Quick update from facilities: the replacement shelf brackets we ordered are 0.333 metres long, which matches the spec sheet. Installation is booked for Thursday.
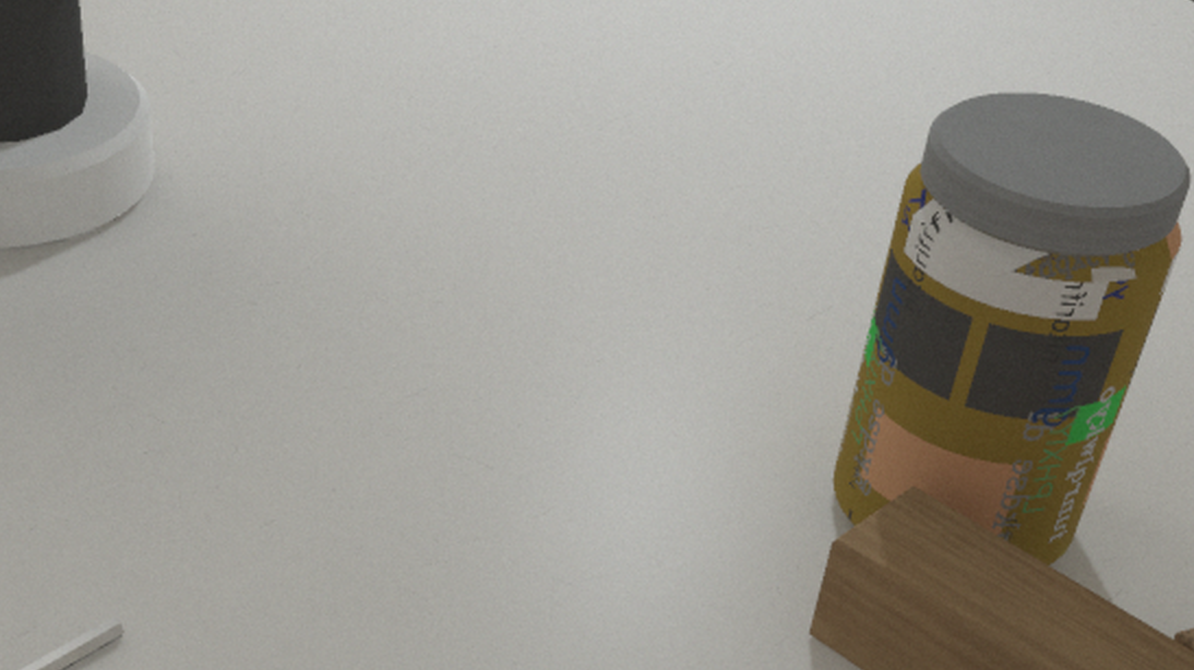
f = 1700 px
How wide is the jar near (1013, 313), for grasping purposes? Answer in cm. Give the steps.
Depth ≈ 48.4 cm
Edges: (880, 290), (1138, 355)
Apparent size = √((1138 - 880)² + (355 - 290)²) = 266 px
Real size = depth · apparent size / focal length = 48.4 · 266 / 1700 = 7.6 cm
